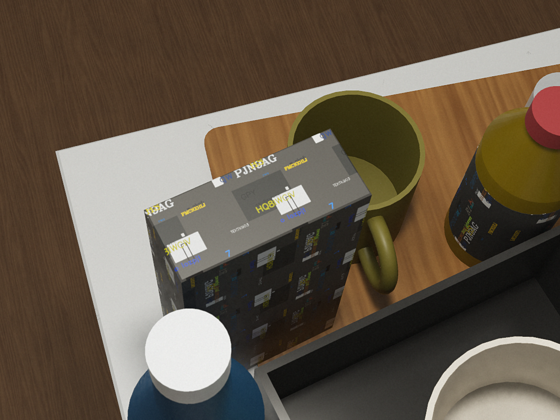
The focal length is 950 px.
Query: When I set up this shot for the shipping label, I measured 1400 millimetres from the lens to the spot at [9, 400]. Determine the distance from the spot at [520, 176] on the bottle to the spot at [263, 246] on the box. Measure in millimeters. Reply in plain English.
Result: Straight line: 172 millimetres.
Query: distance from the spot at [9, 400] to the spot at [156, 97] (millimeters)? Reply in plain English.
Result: I get 563 millimetres.
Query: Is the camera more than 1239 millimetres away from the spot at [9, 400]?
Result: Yes.
